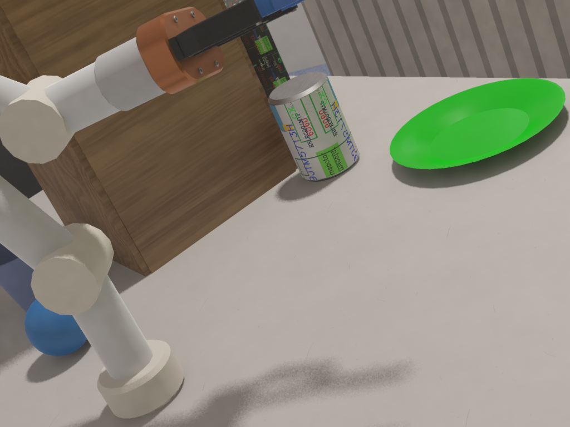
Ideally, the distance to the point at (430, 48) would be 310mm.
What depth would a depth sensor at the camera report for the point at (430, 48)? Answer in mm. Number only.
1505
